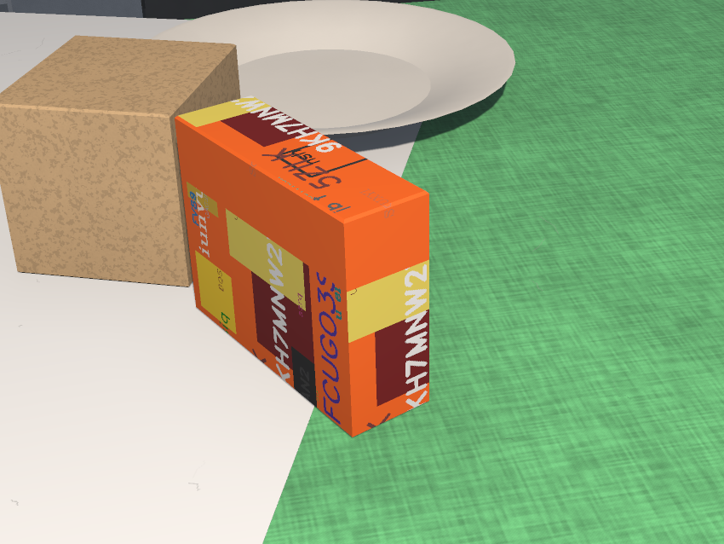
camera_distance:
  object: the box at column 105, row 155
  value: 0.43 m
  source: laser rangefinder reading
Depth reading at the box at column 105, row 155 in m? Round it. 0.43 m.
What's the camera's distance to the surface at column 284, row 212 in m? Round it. 0.36 m.
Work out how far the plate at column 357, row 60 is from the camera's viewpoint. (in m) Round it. 0.65 m.
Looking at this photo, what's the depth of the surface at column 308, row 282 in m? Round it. 0.36 m.
